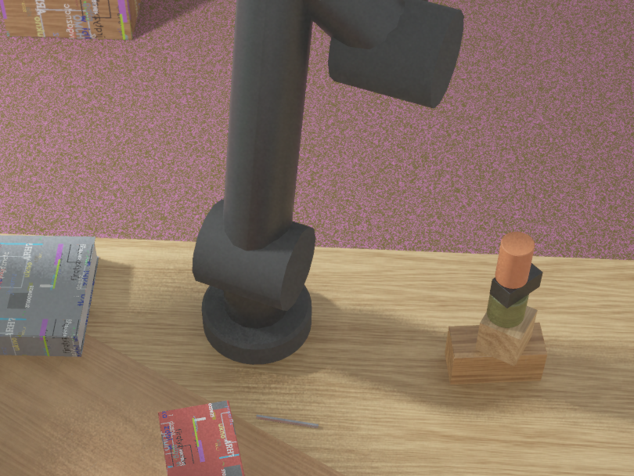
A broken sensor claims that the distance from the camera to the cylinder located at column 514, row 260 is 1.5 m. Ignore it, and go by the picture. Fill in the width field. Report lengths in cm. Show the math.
Distance from the camera: about 116.5 cm
Opposite edges: (498, 256), (531, 263)
Size in pixels = sqrt((531 - 498)^2 + (263 - 256)^2) = 34 px
Focal length: about 1220 px
Actual size = distance from the camera * size in pixels / focal length = 116.5 * 34 / 1220 = 3.2 cm
